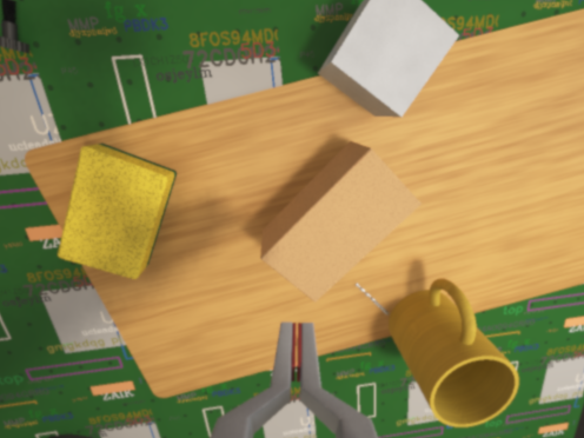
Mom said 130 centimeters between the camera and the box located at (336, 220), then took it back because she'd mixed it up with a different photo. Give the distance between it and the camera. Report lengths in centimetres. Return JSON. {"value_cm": 21.6}
